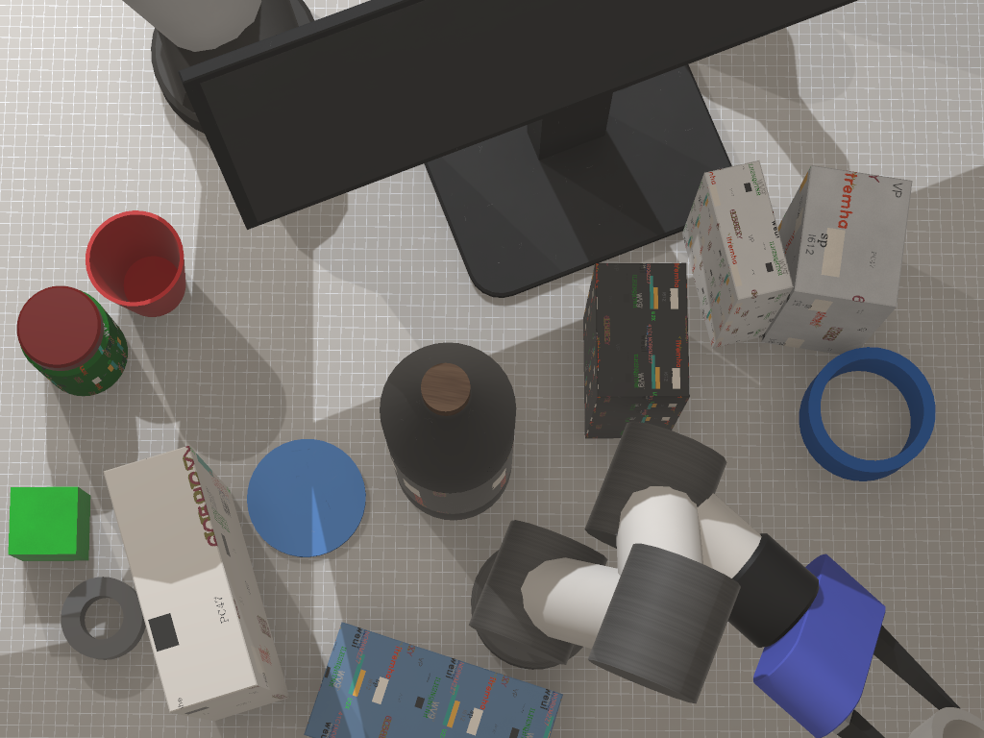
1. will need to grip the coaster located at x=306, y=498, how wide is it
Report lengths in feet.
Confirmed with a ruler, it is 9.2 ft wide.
About 0.3 ft, going by the photo. Is 9.2 ft a typo?
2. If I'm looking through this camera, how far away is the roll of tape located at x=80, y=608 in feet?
5 ft
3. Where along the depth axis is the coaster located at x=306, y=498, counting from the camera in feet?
5.1 ft
